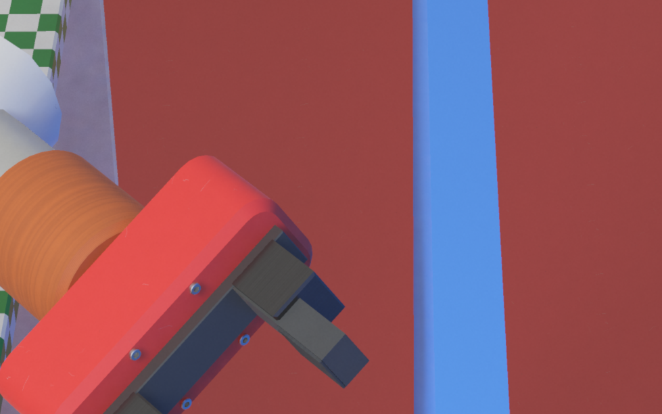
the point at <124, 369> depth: 41.4 inches.
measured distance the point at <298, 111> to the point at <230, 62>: 5.1 inches.
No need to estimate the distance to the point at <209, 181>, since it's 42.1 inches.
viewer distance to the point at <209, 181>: 42.1 inches.
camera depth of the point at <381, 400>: 104.6 inches.
